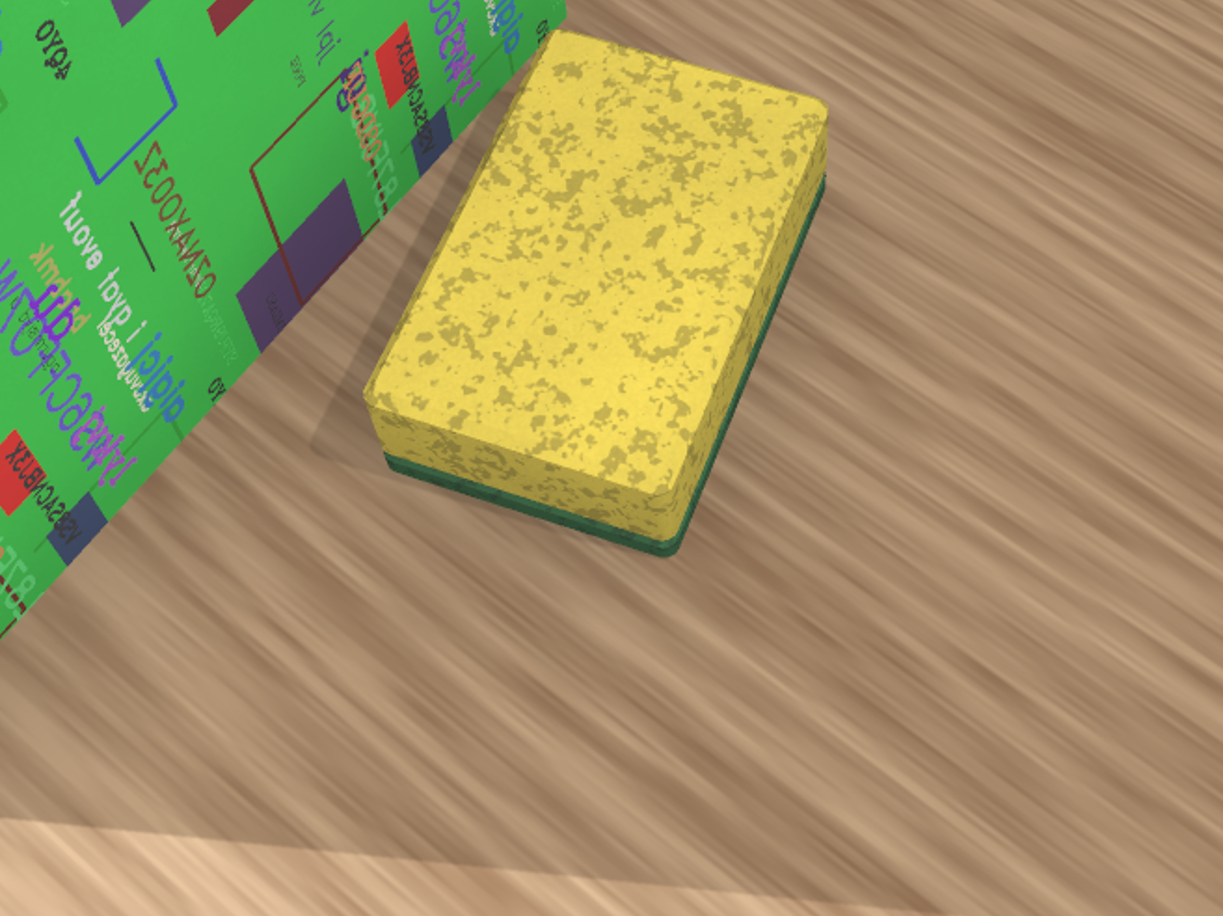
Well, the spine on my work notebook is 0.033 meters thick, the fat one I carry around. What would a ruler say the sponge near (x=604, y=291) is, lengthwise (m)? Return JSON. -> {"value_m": 0.088}
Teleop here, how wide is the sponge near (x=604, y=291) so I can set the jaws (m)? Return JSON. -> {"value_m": 0.06}
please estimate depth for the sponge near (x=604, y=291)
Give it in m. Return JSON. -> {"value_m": 0.352}
